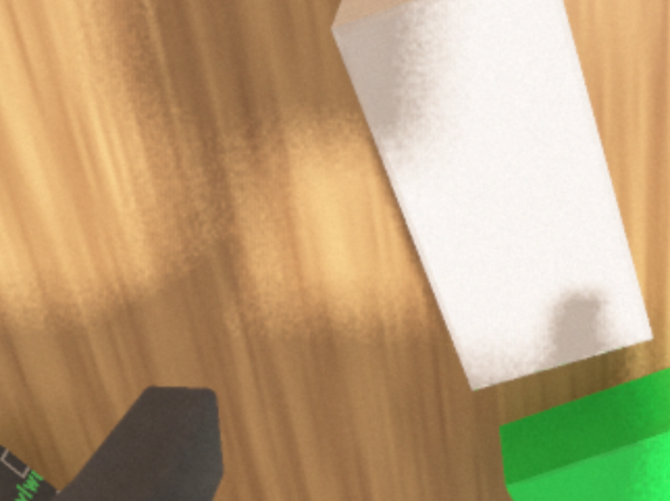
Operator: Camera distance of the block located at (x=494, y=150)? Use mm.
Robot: 190
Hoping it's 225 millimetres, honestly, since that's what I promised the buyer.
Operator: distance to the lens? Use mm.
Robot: 190
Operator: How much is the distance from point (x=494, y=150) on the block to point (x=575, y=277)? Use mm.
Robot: 34
